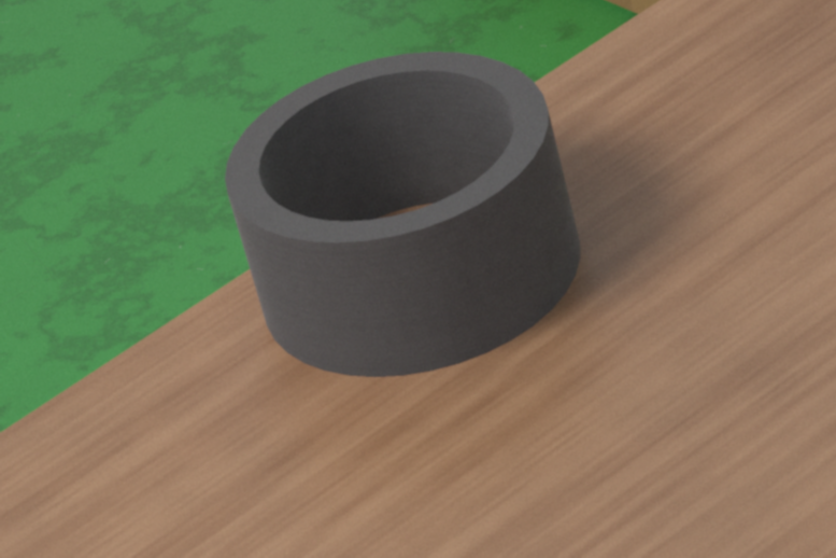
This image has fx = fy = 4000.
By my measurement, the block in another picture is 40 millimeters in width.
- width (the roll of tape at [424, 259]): 95 millimeters.
